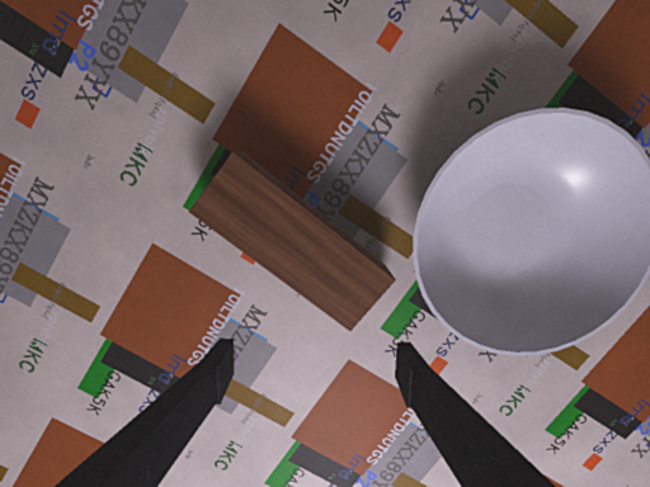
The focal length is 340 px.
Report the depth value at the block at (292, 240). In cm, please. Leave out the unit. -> 24.1
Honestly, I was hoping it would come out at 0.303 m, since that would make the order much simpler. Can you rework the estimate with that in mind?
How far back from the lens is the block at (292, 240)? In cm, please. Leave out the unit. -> 24.1
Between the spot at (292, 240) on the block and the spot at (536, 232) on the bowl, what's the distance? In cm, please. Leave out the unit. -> 20
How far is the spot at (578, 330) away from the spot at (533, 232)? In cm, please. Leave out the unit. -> 8.1
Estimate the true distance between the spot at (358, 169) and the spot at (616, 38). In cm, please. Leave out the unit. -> 21.2
